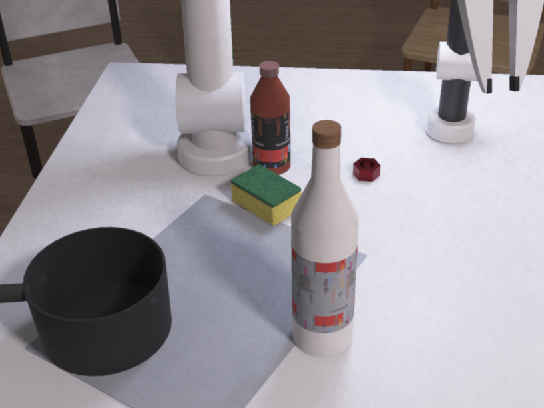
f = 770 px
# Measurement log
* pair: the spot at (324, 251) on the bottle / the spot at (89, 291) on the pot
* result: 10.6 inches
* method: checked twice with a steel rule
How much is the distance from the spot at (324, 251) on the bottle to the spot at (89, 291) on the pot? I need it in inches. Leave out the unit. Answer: 10.6
